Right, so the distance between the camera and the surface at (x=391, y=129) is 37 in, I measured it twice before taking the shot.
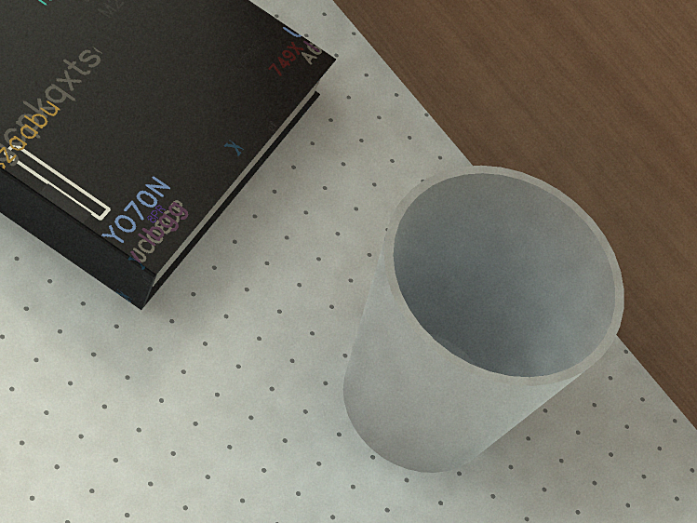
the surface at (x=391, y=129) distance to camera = 37 in.
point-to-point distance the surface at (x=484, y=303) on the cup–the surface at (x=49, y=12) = 9 in.
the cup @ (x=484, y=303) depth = 34 in.
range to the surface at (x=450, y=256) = 33 in.
